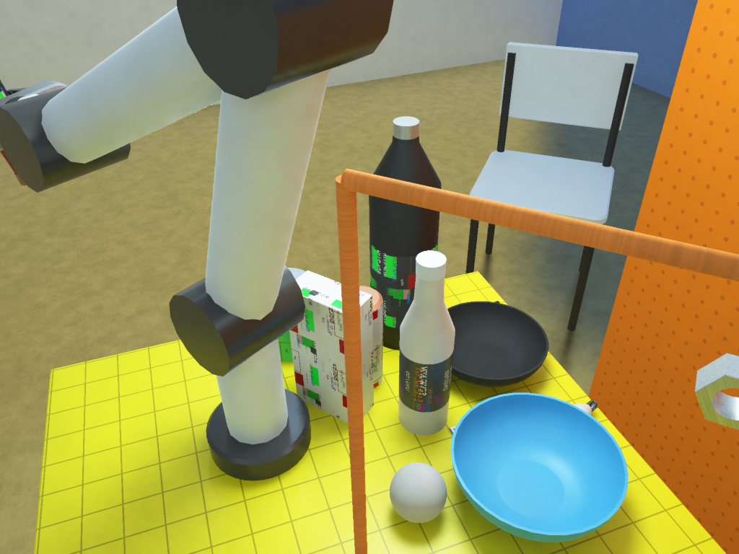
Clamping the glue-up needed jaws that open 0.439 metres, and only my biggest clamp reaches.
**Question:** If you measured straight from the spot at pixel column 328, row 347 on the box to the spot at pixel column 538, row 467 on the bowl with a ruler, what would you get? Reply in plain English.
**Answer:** Looks like 0.269 metres.

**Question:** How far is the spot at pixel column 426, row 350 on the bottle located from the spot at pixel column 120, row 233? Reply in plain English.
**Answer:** It comes to 2.429 metres.

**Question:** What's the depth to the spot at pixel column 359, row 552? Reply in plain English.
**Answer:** Its depth is about 0.439 metres.

